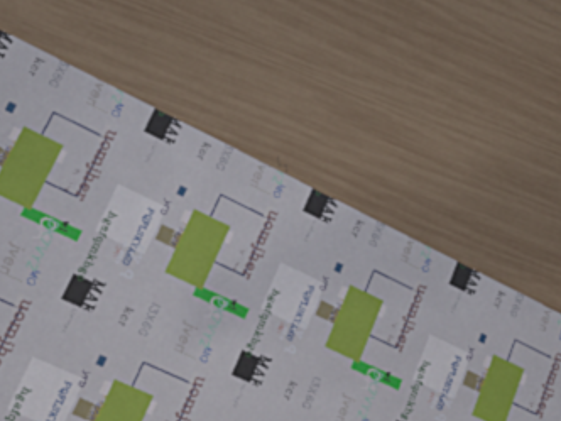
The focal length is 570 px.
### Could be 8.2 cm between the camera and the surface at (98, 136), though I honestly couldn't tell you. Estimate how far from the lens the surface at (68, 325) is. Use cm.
15.9 cm

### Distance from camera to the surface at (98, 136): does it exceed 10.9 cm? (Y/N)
Y

